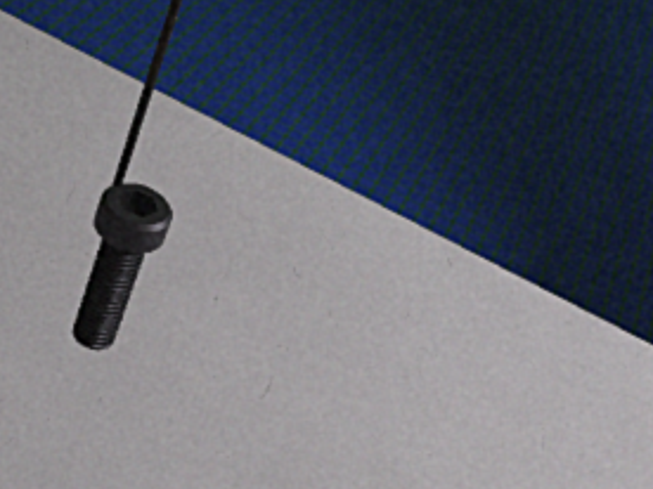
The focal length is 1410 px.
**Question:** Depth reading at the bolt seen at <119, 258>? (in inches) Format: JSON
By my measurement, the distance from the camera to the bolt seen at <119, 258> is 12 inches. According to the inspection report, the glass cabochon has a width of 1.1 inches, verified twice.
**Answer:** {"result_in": 12}

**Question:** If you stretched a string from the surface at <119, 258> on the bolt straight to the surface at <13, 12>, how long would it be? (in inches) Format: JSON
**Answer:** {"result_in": 92.2}

